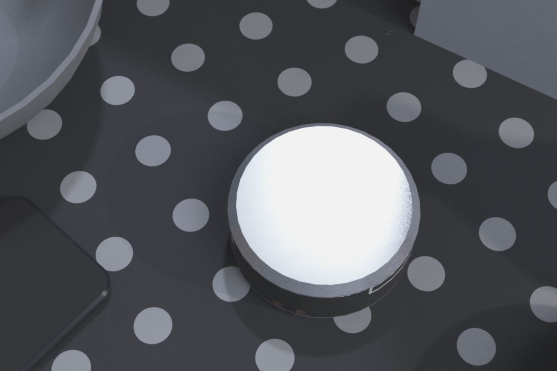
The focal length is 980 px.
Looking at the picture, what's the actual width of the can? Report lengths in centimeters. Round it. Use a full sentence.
The can has a width of 8cm.

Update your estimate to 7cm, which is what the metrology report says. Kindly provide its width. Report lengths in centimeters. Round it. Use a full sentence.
In reality, the can is 7cm wide.

